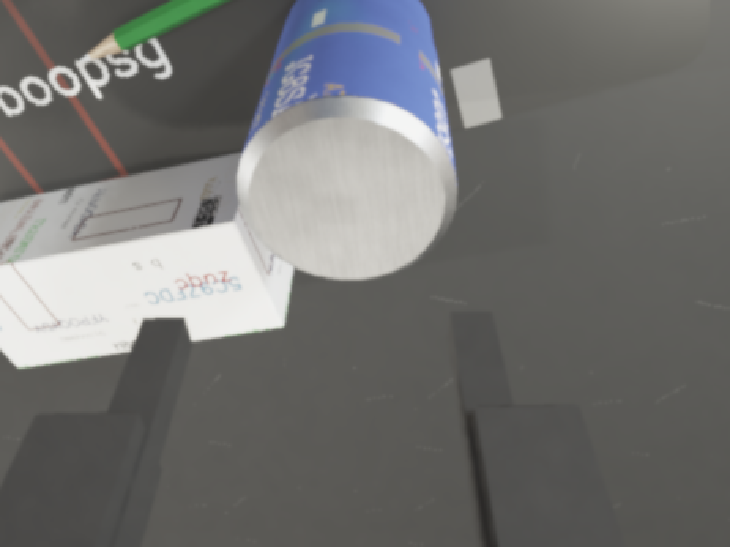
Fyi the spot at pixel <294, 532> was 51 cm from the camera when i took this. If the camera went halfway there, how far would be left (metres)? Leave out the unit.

0.255

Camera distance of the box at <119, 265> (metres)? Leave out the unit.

0.248

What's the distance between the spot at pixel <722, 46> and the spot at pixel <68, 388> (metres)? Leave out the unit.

0.391

